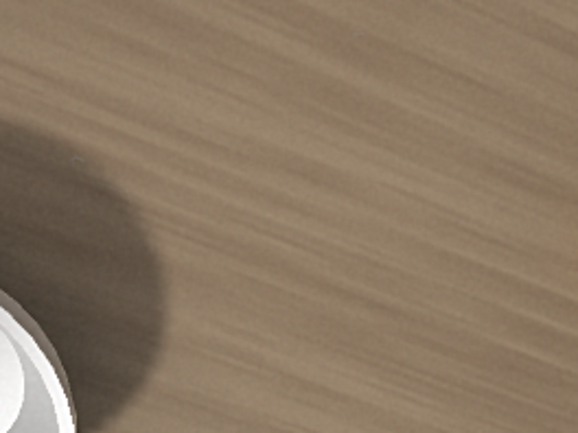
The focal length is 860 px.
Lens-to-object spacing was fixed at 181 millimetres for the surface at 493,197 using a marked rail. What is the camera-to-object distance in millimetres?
It's 181 millimetres.
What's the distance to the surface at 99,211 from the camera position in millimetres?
The camera is 190 millimetres from the surface at 99,211.
